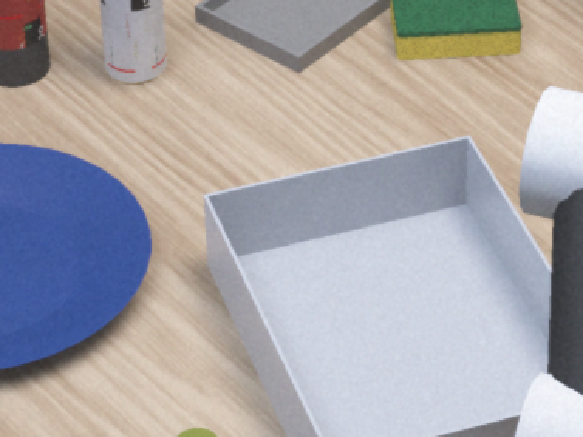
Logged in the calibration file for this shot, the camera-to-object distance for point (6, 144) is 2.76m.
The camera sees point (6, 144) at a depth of 2.76m.
